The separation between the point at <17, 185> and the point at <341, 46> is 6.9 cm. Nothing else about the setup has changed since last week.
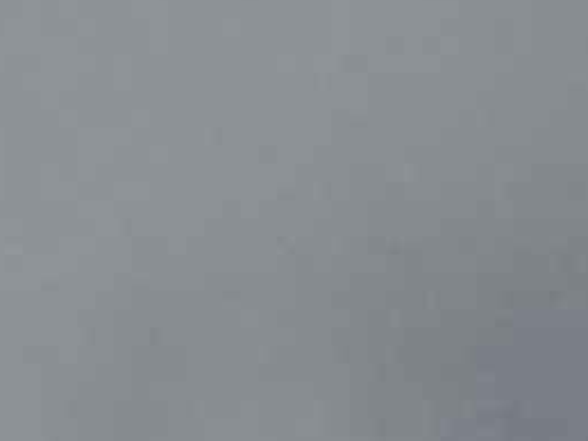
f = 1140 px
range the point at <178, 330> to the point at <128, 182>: 3 cm
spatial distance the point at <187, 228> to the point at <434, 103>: 5.4 cm
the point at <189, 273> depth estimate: 22.3 cm
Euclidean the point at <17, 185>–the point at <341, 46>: 6.9 cm
